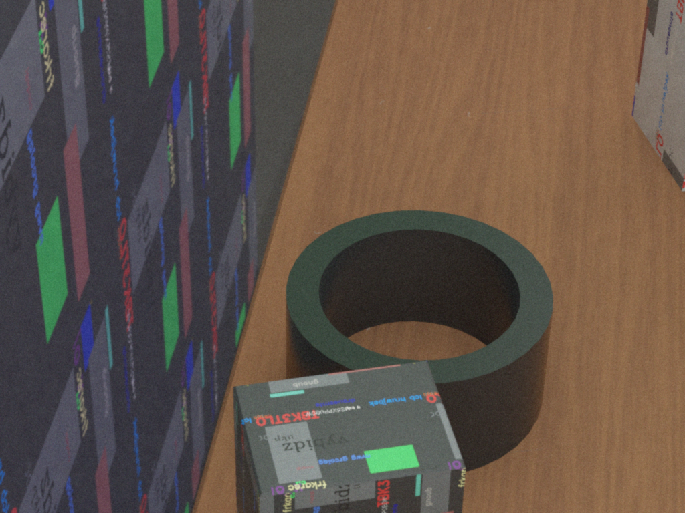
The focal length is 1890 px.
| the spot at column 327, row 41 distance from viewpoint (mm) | 931 |
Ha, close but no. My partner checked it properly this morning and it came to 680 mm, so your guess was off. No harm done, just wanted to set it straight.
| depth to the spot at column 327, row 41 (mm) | 680 |
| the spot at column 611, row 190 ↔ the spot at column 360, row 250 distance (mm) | 113 |
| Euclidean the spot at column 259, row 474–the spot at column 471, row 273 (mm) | 131 |
